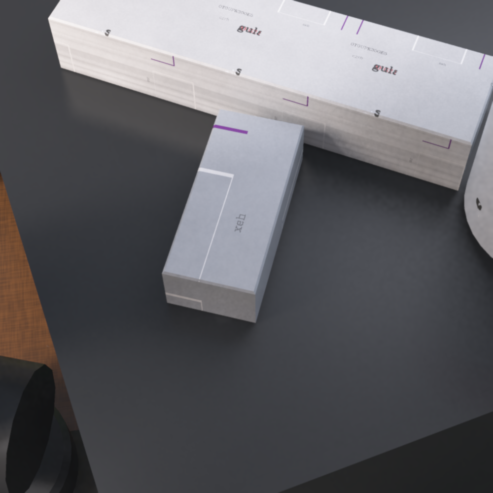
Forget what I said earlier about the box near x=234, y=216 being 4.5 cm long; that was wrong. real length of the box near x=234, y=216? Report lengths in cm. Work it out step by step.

Distance ~ 40.8 cm
Opposite edges: (205, 310), (260, 117)
Size in the image = sqrt((260 - 205)**2 + (310 - 117)**2) = 201 px
Focal length ~ 990 px
Actual size = distance * size in the image / focal length = 40.8 * 201 / 990 = 8.3 cm
